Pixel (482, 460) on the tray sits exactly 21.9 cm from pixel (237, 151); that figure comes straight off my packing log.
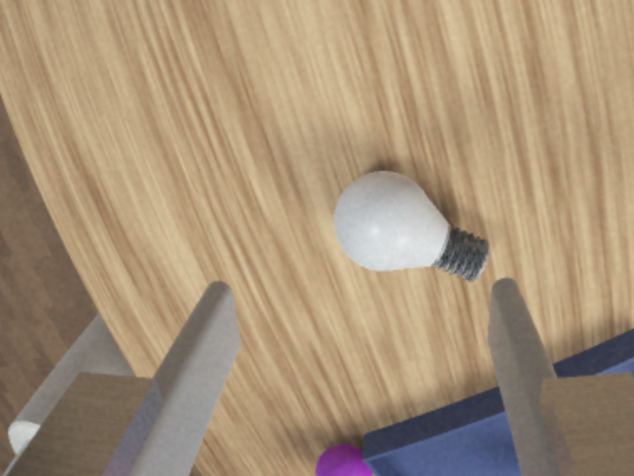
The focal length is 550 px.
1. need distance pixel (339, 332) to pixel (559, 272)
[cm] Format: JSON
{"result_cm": 11}
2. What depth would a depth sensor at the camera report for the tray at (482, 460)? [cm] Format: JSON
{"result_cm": 29}
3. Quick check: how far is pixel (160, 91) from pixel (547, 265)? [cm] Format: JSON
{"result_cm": 19.1}
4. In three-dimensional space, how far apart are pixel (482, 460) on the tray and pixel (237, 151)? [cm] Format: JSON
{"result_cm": 21.9}
